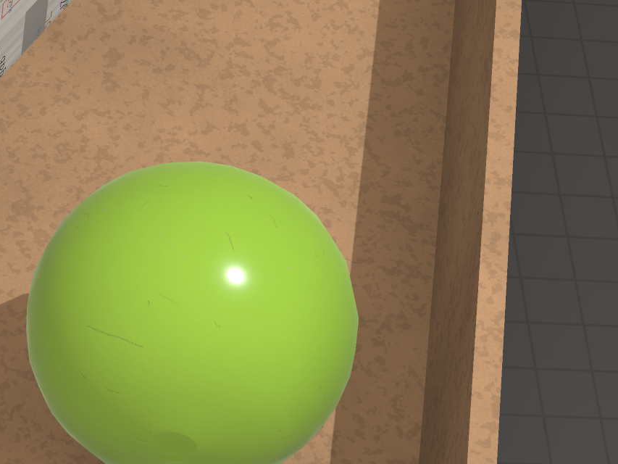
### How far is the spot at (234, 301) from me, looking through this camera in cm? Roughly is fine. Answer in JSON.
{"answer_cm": 58}

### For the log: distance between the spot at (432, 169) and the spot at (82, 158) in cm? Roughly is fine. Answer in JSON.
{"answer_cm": 10}

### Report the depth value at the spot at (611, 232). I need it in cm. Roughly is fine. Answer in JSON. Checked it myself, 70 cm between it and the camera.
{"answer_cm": 70}

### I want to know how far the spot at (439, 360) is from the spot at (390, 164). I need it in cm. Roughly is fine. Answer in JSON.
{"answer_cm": 9}

